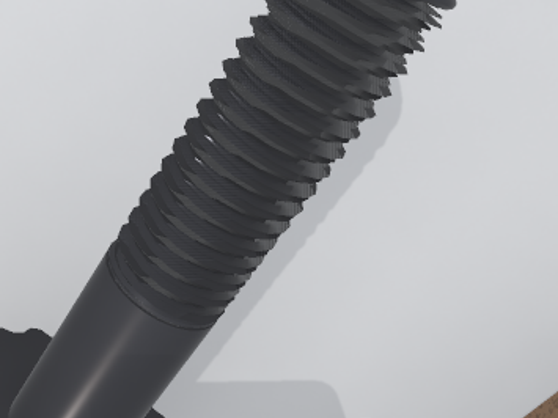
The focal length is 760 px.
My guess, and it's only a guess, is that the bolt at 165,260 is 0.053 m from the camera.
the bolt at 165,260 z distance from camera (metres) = 0.101
